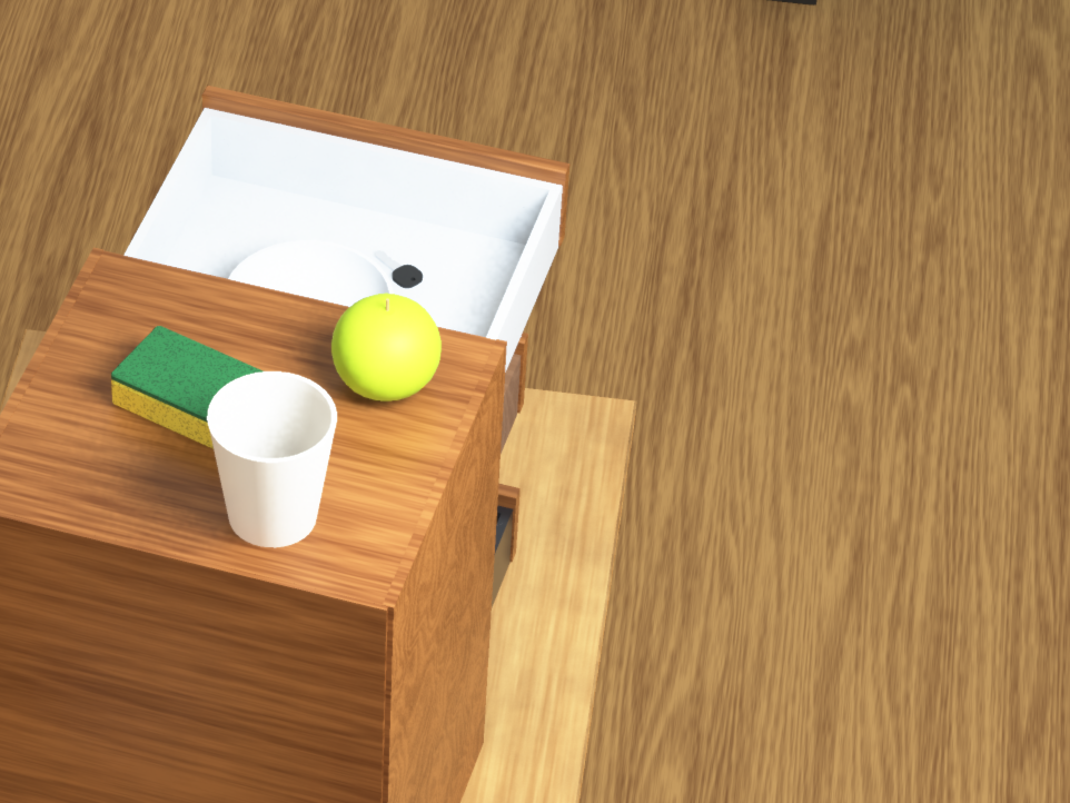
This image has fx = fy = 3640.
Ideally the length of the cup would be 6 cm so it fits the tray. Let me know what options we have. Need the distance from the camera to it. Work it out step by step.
Physical span ≈ 12.0 cm
Edge pixels: (247, 541), (280, 373)
Span in the image = √((280 - 247)² + (541 - 373)²) = 171 px
Distance from the camera = focal length · physical span / span in the image = 3640 · 12.0 / 171 = 255.4 cm
